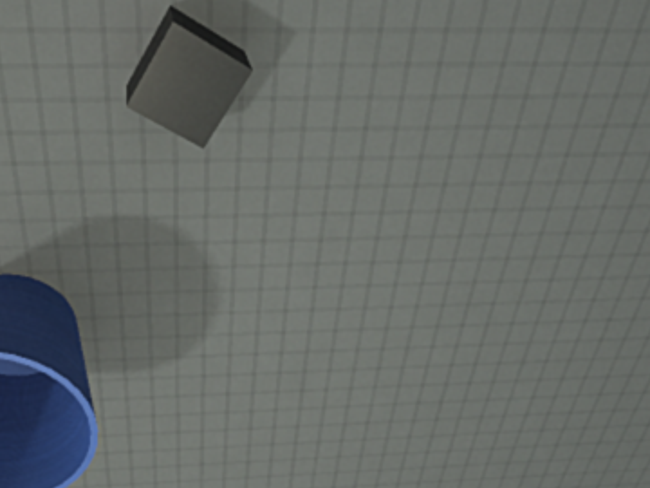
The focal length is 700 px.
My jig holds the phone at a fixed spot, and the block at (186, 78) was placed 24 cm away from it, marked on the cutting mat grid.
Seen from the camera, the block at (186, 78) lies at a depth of 24 cm.
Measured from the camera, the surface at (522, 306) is 35.9 cm away.
